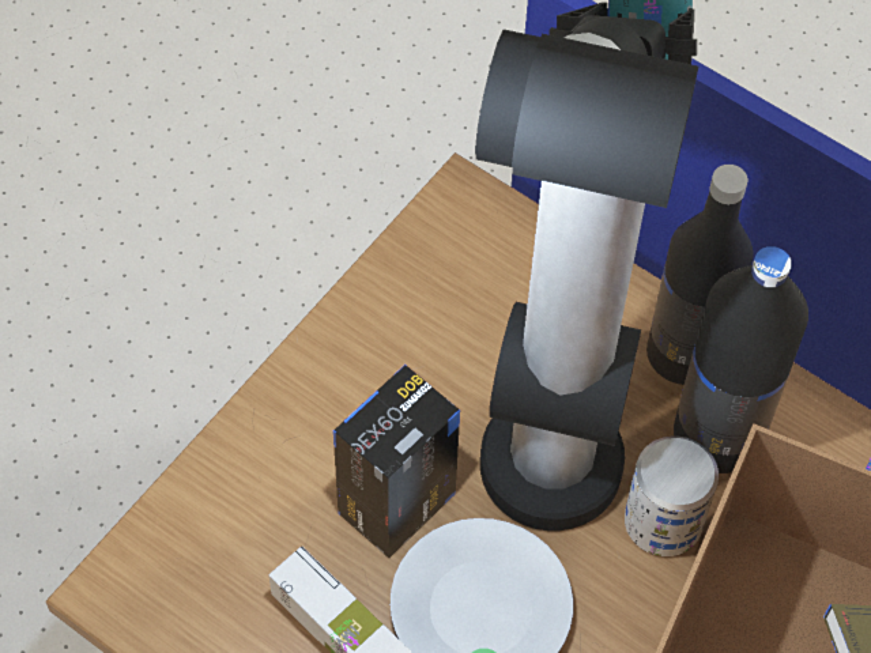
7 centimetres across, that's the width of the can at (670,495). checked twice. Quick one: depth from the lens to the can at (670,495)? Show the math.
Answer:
Actual size = 7.0 cm (given)
Opposite edges: (632, 486), (710, 506)
Size in pixels = √((710 - 632)² + (506 - 486)²) = 81 px
Focal length ≈ 1940 px
Distance from the camera = focal length × actual size / size in pixels = 1940 × 7.0 / 81 = 167.7 cm
